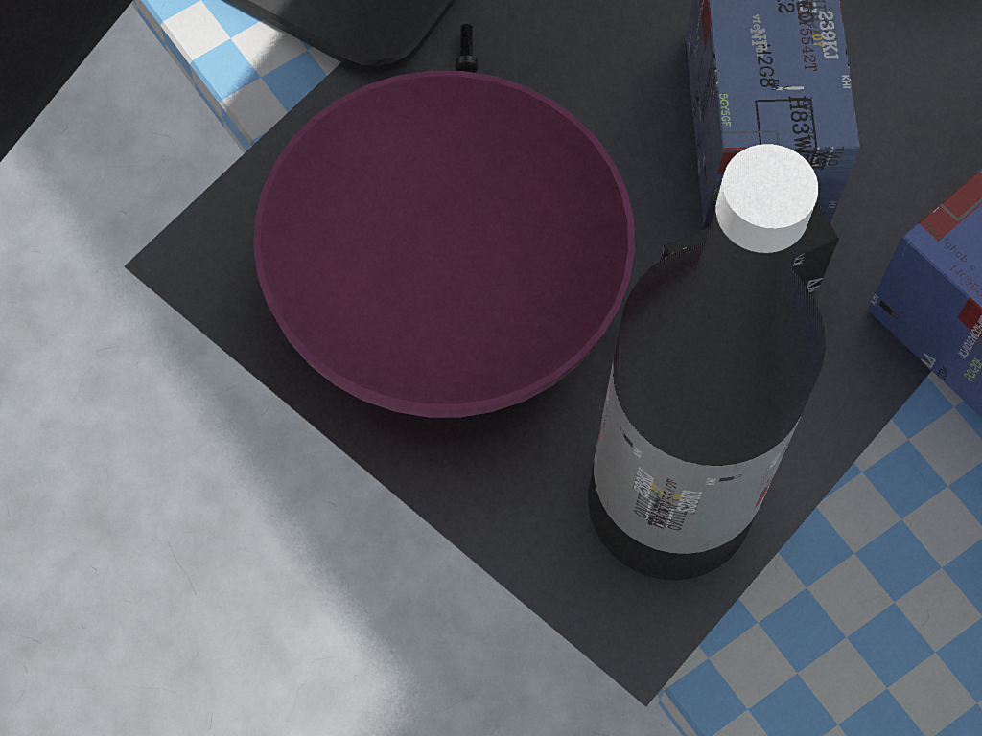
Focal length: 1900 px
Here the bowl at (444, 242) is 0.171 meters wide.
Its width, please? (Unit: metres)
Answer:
0.171
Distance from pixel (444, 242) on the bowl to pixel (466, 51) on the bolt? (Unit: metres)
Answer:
0.106
